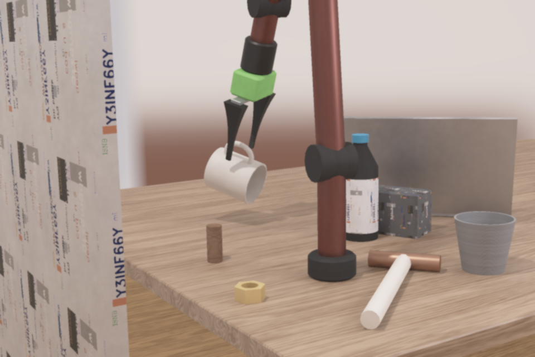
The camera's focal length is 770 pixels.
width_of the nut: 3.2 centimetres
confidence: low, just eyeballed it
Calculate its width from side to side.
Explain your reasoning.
Distance ≈ 106.6 cm
Endpoints: (235, 293), (265, 291)
Apparent size = √((265 - 235)² + (293 - 291)²) = 30 px
Real size = distance × apparent size / focal length = 106.6 × 30 / 770 = 4.2 cm
